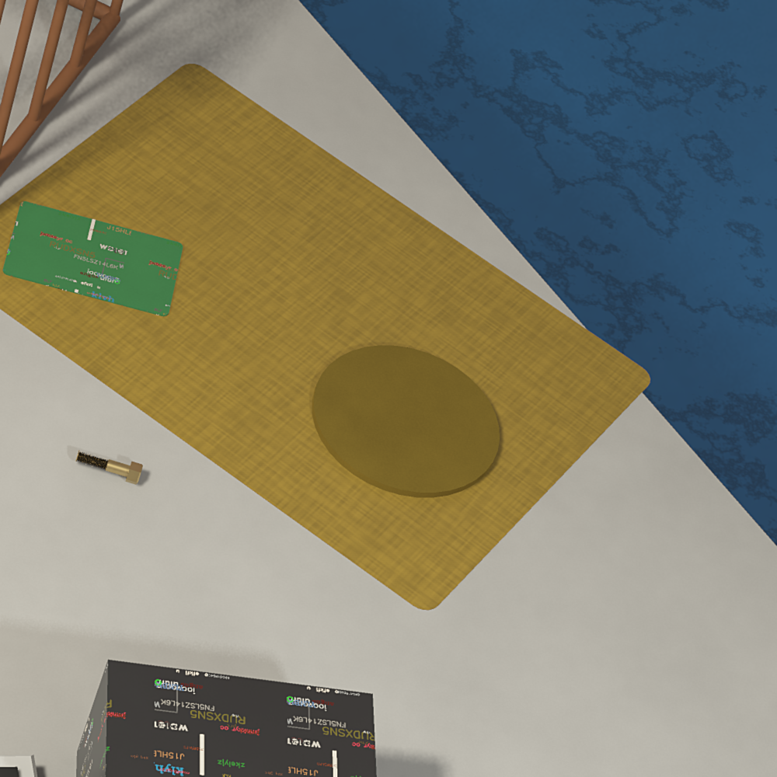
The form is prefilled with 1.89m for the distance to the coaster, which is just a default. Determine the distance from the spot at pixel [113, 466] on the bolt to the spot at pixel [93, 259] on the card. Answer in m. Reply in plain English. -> The vector from the spot at pixel [113, 466] on the bolt to the spot at pixel [93, 259] on the card has a length of 0.14m.
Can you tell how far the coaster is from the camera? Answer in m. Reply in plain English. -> The camera sees the coaster at a depth of 1.62m.
